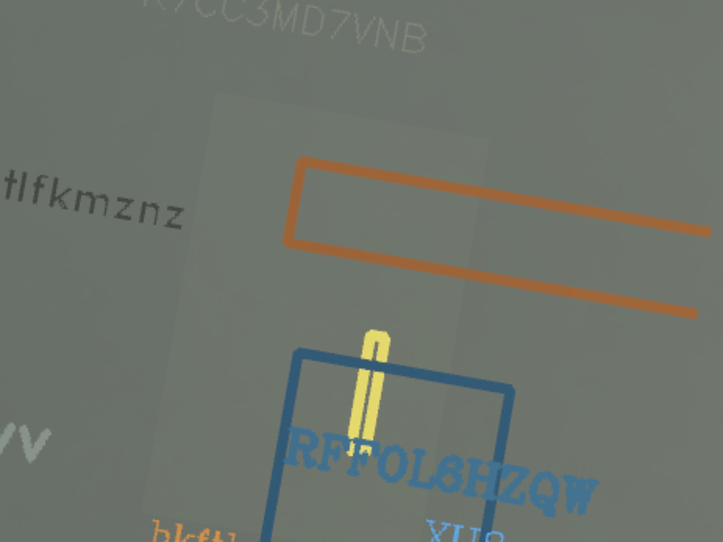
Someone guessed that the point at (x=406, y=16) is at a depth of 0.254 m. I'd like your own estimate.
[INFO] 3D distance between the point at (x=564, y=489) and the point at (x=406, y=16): 0.07 m
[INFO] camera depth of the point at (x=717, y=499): 0.27 m
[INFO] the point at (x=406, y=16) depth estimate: 0.273 m
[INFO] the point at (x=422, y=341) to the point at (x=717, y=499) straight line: 0.047 m
